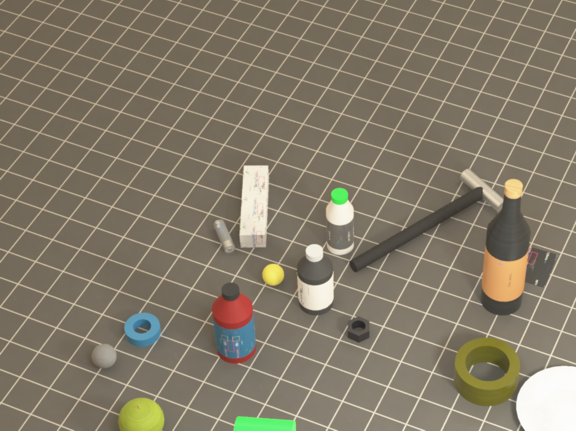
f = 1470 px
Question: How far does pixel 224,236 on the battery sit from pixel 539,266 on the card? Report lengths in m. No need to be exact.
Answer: Taking depth into account, pixel 539,266 on the card and pixel 224,236 on the battery are 0.6 m apart.

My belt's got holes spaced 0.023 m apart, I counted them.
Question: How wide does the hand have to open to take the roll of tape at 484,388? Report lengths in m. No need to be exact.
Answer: The roll of tape at 484,388 has a width of 0.1 m.

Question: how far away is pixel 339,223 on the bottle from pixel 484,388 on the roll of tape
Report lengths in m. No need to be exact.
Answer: Between pixel 484,388 on the roll of tape and pixel 339,223 on the bottle, the distance is 0.4 m.

